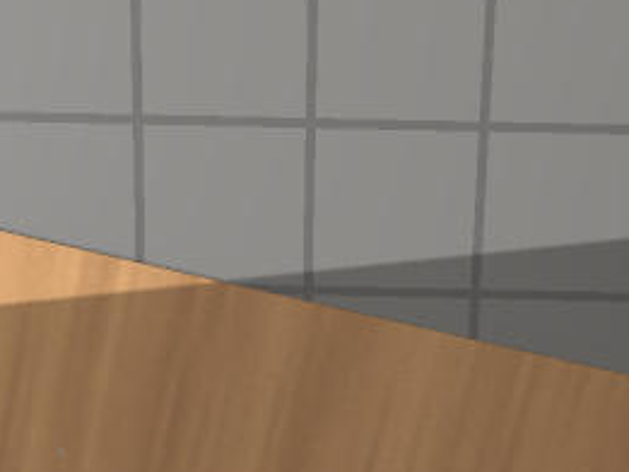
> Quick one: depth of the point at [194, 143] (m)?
The point at [194, 143] is at a depth of 0.115 m.
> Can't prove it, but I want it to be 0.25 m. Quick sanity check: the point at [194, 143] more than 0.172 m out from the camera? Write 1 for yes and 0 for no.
0
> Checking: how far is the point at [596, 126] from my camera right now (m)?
The camera is separated from the point at [596, 126] by 0.113 m.
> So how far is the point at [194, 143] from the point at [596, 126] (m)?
As the crow flies, the point at [194, 143] to the point at [596, 126] is 0.046 m.
